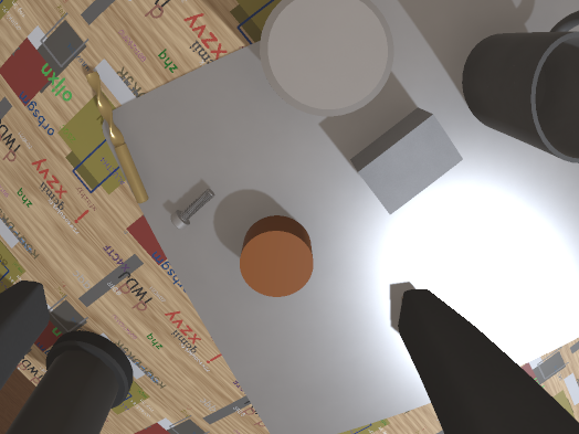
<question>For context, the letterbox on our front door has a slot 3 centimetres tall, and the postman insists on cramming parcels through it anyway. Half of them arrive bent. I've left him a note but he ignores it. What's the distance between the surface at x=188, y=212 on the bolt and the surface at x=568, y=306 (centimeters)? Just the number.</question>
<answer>38</answer>
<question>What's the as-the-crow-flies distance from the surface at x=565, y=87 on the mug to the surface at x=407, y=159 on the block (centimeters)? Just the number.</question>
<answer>14</answer>
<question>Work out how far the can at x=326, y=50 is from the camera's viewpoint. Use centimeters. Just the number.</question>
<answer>21</answer>
